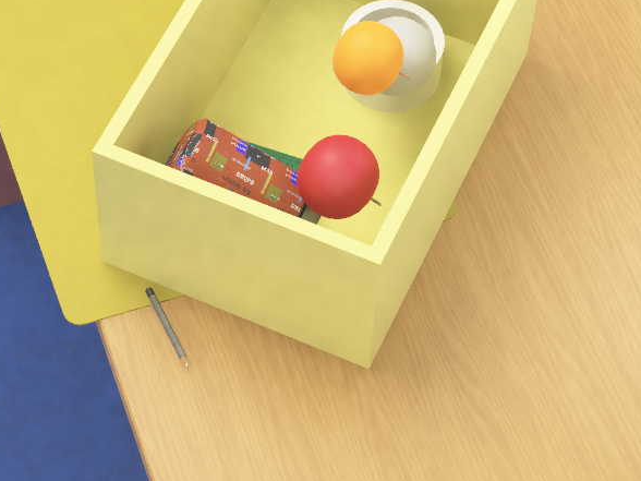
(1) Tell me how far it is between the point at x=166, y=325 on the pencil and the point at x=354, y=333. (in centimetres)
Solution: 17
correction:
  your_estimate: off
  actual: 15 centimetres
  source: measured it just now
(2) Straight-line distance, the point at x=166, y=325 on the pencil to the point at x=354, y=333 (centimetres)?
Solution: 15
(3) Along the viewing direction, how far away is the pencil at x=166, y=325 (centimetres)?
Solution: 168
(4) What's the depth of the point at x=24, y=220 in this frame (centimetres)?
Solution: 269
